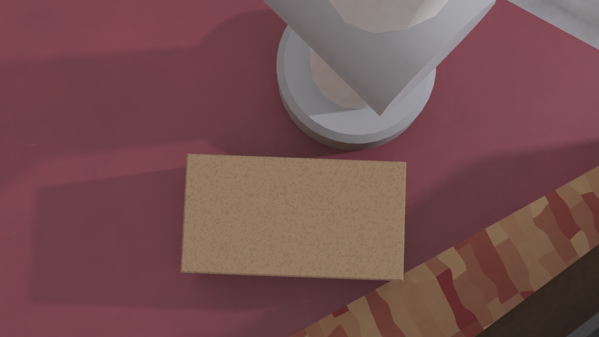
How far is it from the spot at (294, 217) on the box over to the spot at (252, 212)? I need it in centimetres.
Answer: Roughly 2.1 cm
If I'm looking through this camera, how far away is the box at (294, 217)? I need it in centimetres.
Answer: Roughly 43 cm
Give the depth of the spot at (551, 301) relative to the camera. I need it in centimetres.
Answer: Roughly 42.9 cm
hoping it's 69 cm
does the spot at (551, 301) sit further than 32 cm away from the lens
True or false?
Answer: True
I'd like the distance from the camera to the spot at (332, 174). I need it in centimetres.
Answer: Roughly 43.2 cm
